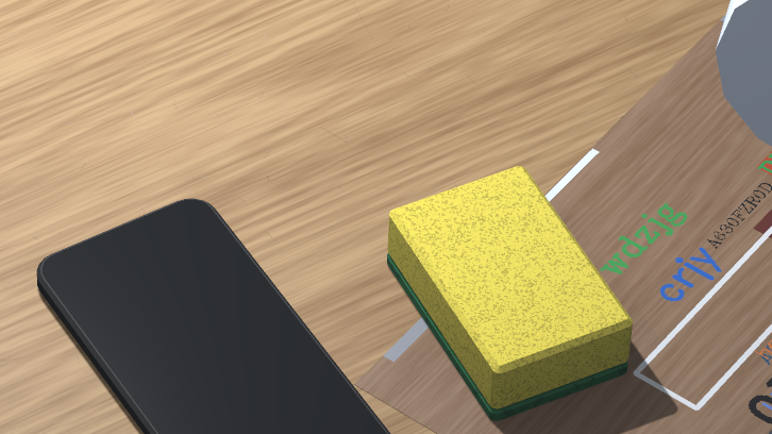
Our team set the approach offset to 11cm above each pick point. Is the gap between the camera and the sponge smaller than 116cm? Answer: no
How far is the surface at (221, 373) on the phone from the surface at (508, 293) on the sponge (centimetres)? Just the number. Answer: 11
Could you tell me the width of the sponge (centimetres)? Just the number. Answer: 6
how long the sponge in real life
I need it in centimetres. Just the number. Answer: 9
